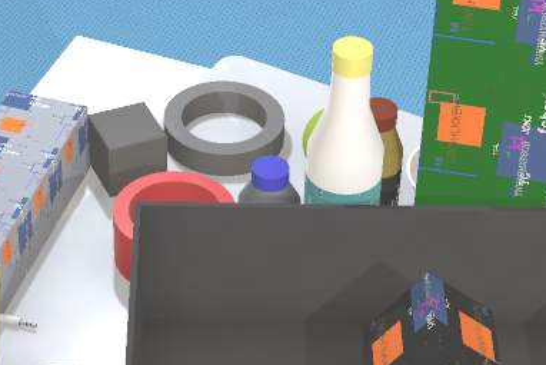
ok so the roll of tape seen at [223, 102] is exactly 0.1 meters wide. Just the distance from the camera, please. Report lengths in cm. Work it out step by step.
Physical span = 10.0 cm, as given
Opposite edges: (165, 128), (283, 128)
Span in pixels = 283 − 165 = 118 px
Focal length ≈ 1900 px
Depth = focal length × physical span ÷ span in pixels = 1900 × 10.0 ÷ 118 = 161.0 cm
